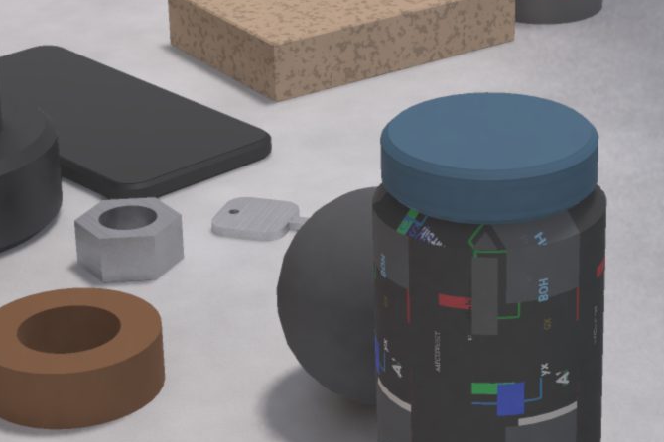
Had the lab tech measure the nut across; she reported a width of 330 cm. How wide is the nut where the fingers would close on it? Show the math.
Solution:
330 cm can't be right, so I'll go by the picture.
Distance from the camera ≈ 73.9 cm
Endpoints: (76, 243), (181, 237)
Apparent size = √((181 - 76)² + (243 - 237)²) = 105 px
Focal length ≈ 2130 px
True size = distance from the camera × apparent size / focal length = 73.9 × 105 / 2130 = 3.6 cm
